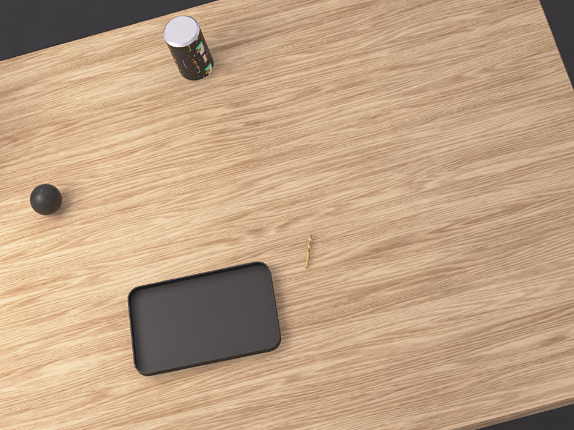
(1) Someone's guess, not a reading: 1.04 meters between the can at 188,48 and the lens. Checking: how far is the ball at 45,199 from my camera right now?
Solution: Approximately 2.18 meters.
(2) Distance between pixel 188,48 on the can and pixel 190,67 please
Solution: It's about 0.06 meters.
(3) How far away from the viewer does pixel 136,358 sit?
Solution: Looks like 2.08 meters.
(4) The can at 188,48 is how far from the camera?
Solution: The camera is 2.2 meters from the can at 188,48.
